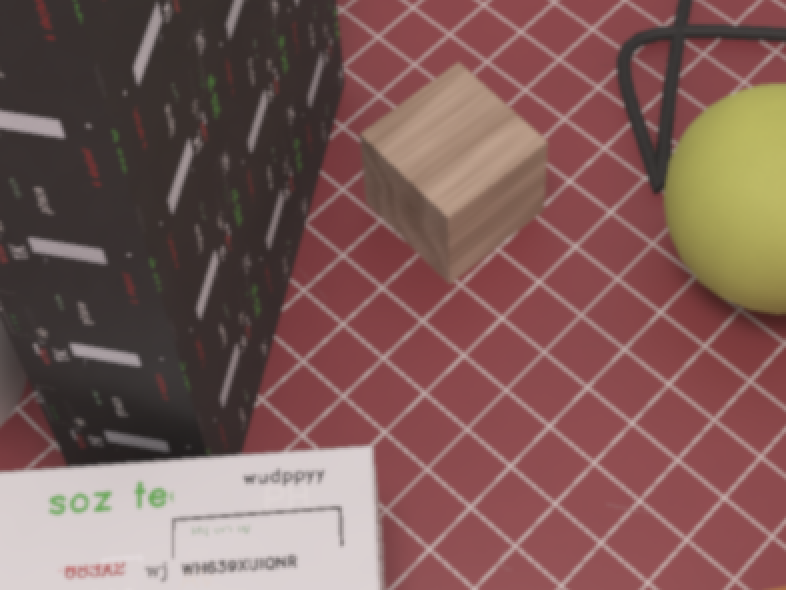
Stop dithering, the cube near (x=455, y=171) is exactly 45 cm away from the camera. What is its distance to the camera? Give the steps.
Distance from the camera ≈ 45.0 cm (given)
Answer: 45.0 cm
